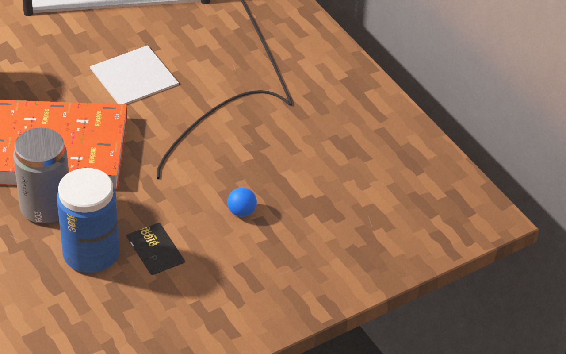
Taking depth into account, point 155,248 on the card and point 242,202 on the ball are 0.14 m apart.
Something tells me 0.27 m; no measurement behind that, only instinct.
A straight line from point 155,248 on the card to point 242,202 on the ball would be 0.14 m long.
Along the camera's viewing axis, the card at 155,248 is 2.26 m out.
